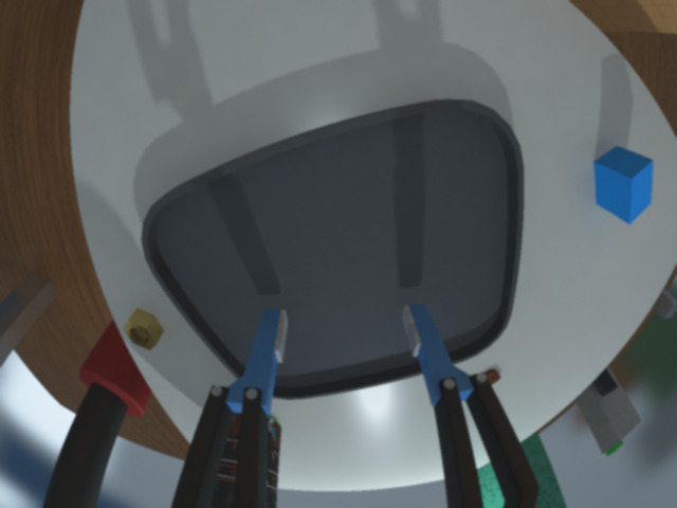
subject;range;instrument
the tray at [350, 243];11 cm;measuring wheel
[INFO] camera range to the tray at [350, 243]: 11 cm
